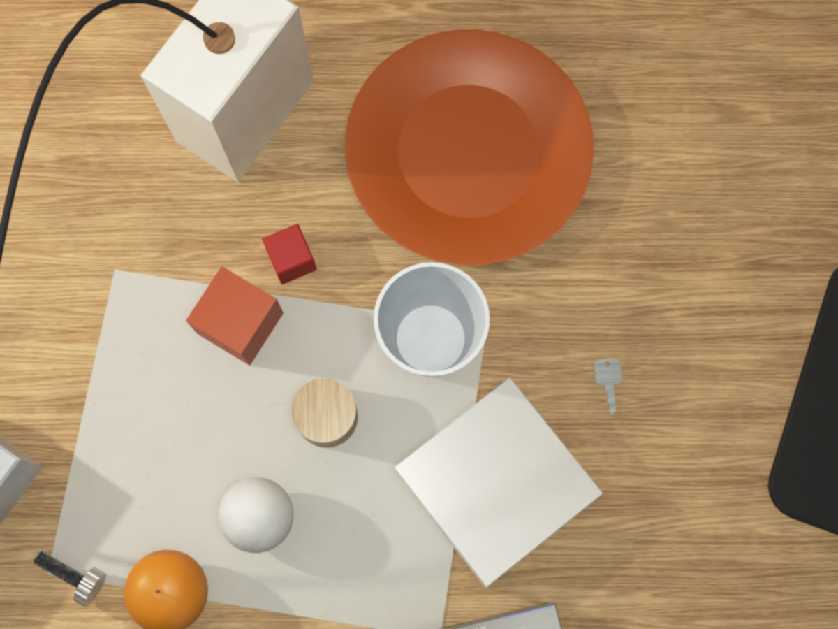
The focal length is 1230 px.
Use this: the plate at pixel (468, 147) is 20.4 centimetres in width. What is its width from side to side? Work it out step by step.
Real size = 20.4 cm (from the question)
There's nothing to calculate: the width is 20.4 cm.
